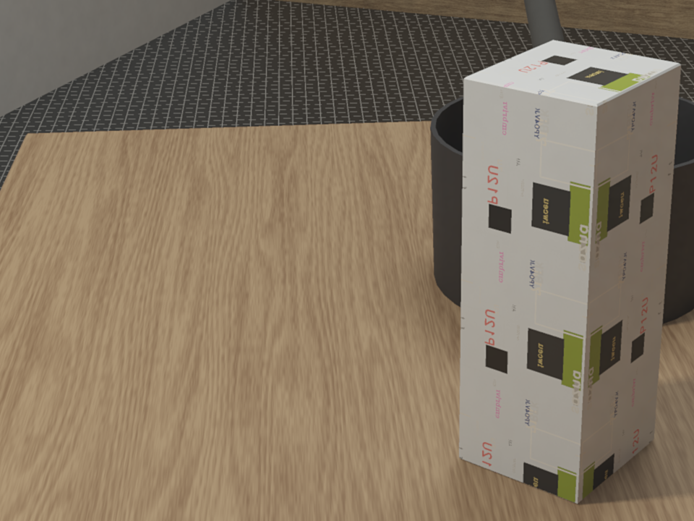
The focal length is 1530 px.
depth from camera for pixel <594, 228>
About 64.4 cm from the camera.
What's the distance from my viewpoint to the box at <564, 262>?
Around 65.6 cm.
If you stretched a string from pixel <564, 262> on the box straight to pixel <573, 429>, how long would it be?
approx 8 cm
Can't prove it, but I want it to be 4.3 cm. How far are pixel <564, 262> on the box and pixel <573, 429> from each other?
Roughly 8 cm in a straight line.
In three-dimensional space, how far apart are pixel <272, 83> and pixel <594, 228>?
350 cm or so.
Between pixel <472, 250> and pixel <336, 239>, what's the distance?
Just about 30.4 cm.
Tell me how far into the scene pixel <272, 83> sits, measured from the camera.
The camera is 410 cm from pixel <272, 83>.
